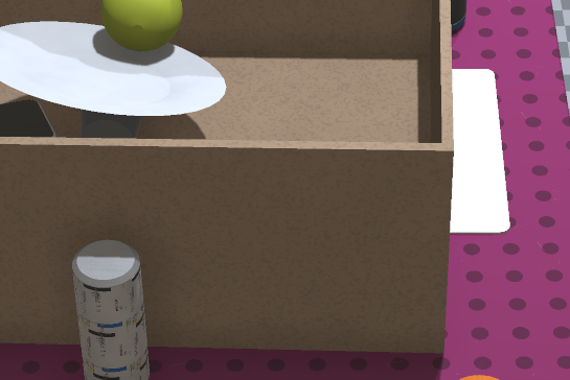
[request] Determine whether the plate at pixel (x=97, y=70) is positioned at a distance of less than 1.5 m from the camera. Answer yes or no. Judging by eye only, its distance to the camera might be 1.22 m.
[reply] no
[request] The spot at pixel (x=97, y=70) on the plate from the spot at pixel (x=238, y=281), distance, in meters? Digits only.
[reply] 0.29
